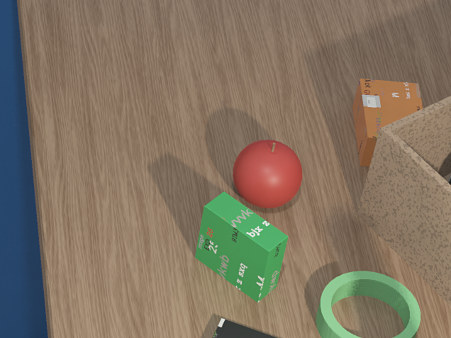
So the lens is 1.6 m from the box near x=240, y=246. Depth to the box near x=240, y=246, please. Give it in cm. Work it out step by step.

Depth ≈ 160.0 cm (given)
So the depth is 160.0 cm.
